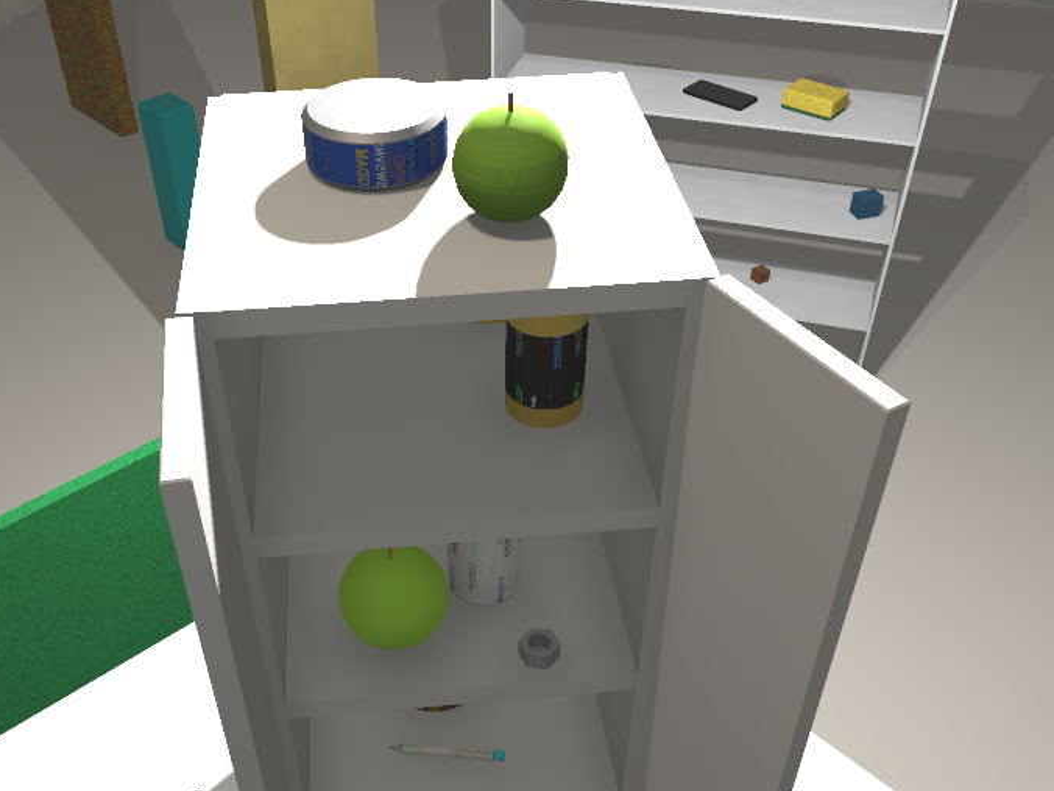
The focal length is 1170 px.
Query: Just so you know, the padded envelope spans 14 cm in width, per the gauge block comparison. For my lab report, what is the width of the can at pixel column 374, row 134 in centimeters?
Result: I'd put it at 8.2 cm.
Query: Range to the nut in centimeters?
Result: Roughly 81.5 cm from the viewpoint.
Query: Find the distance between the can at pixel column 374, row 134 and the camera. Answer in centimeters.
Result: Roughly 65.3 cm from the viewpoint.
